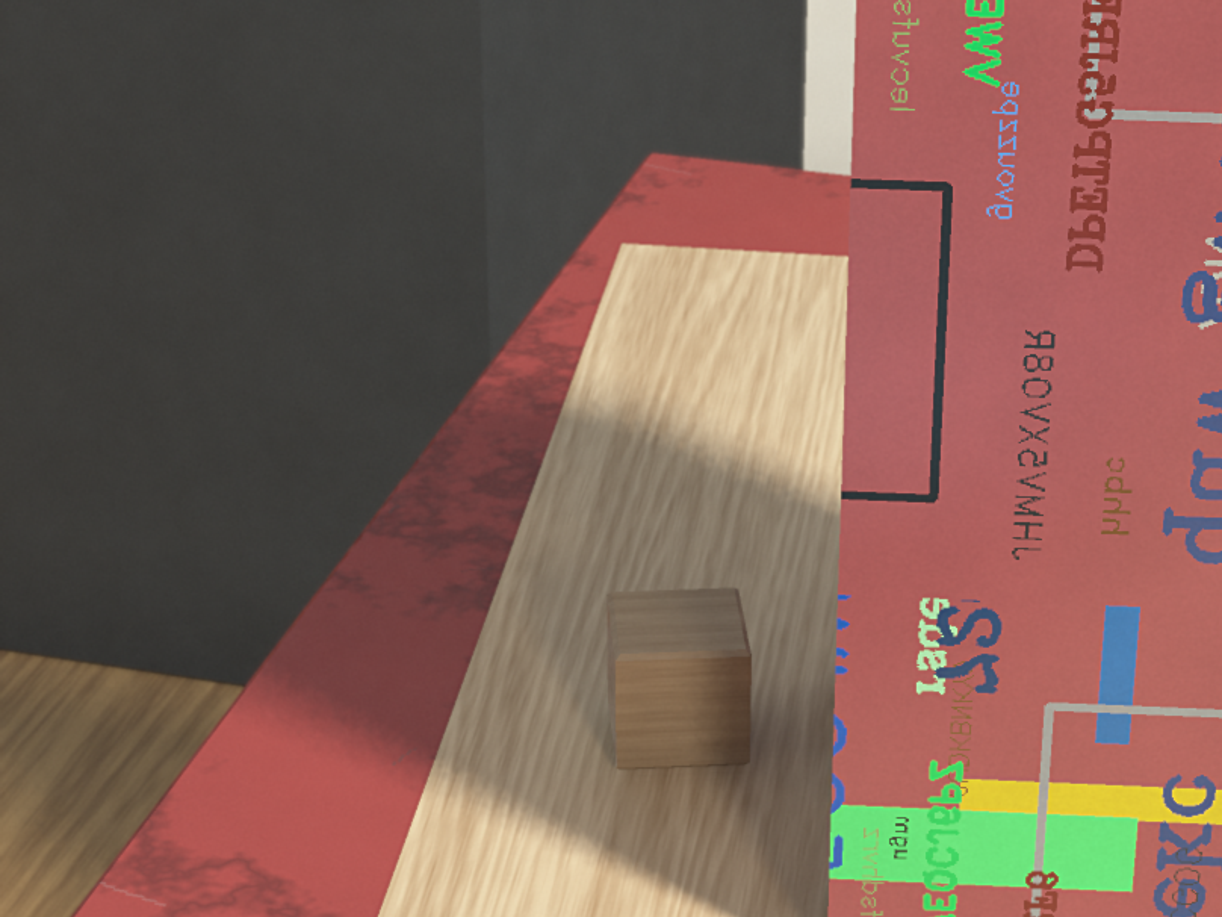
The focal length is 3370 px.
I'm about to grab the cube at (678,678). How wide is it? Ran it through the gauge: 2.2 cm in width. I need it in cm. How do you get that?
Real size ≈ 2.2 cm (from the question)
There's nothing to calculate: the width is 2.2 cm.
